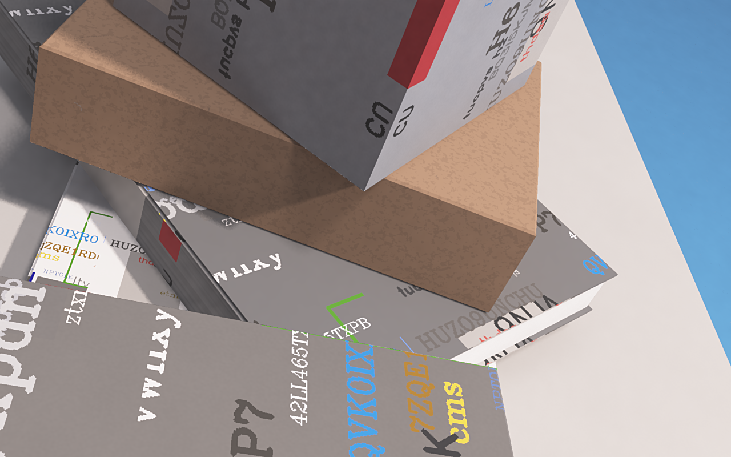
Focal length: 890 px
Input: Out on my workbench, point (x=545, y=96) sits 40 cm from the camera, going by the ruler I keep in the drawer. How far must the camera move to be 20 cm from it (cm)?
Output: 20 cm
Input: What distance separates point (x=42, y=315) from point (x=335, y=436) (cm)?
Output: approx. 4.9 cm
